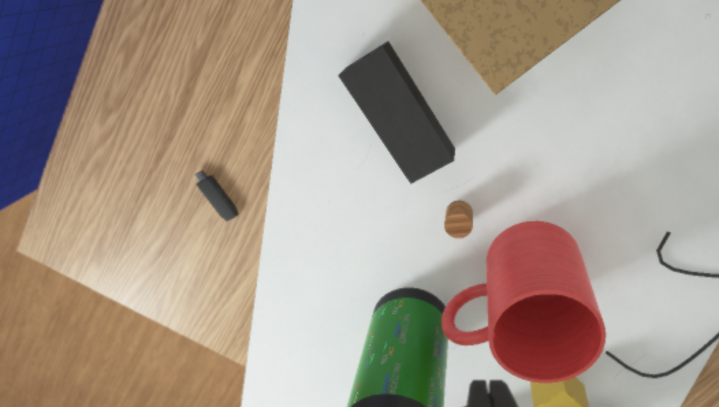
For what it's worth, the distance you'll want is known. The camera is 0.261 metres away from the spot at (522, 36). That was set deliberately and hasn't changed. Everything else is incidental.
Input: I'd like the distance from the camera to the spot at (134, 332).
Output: Approximately 1.228 metres
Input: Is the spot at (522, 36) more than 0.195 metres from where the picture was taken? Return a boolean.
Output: True
